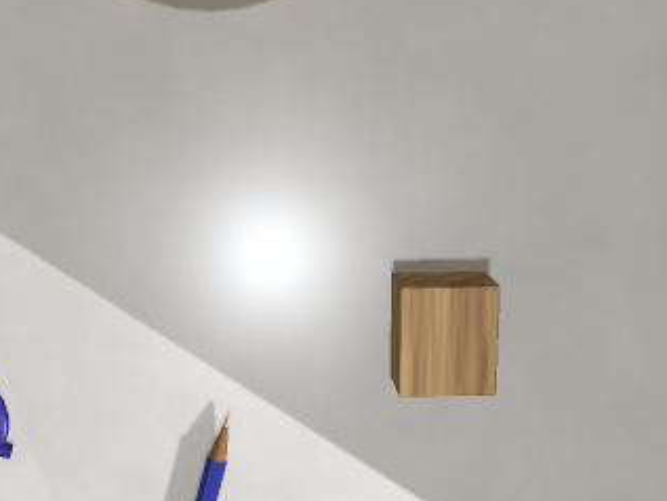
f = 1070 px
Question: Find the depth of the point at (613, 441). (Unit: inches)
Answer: 18.7

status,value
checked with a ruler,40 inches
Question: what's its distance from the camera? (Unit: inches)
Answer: 40

